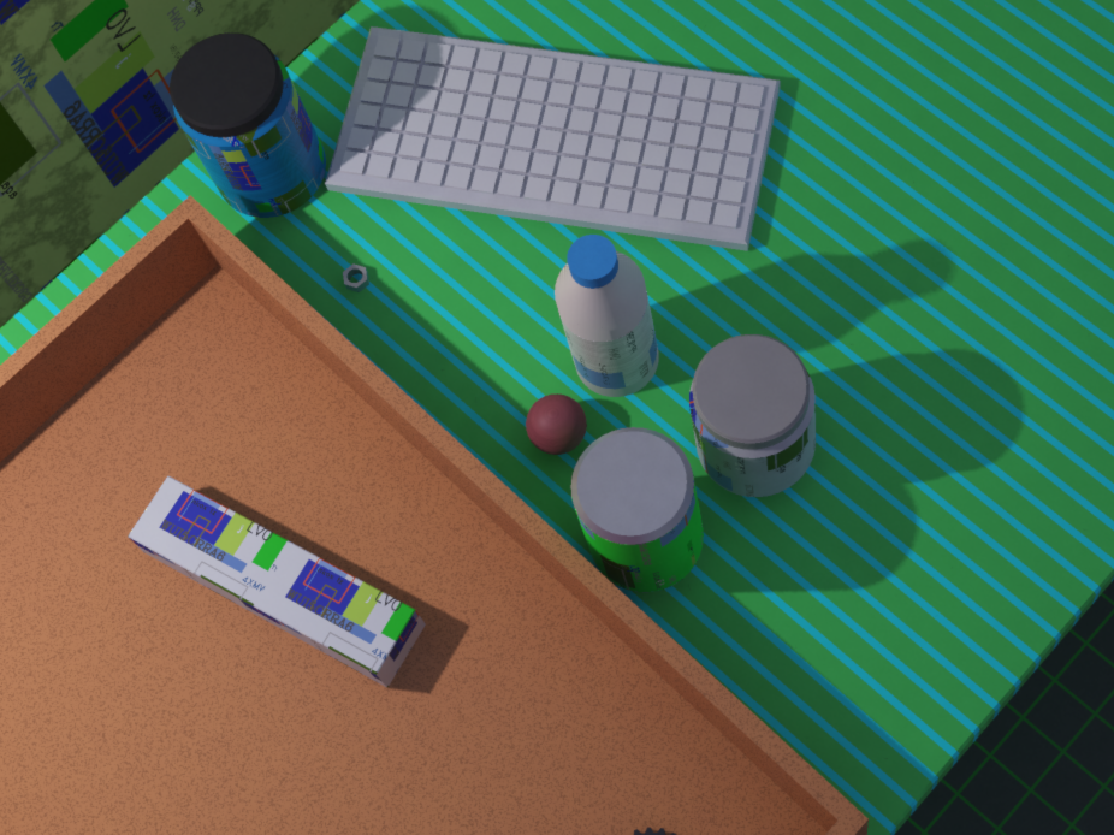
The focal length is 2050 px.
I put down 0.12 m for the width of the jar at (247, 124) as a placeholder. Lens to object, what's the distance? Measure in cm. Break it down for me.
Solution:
Physical span ≈ 7.6 cm
Opposite edges: (196, 151), (299, 99)
Span in the image = √((299 - 196)² + (151 - 99)²) = 115 px
Distance from the camera = focal length × physical span / span in the image = 2050 × 7.6 / 115 = 135.5 cm
